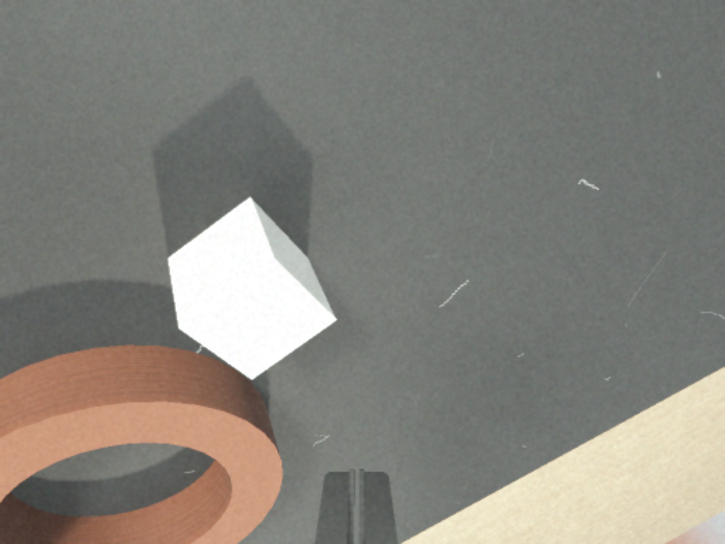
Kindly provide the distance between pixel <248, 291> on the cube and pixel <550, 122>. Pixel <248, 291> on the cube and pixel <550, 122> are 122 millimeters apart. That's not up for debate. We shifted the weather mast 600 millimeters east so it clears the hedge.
122 millimeters
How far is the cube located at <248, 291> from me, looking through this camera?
approximately 160 millimeters
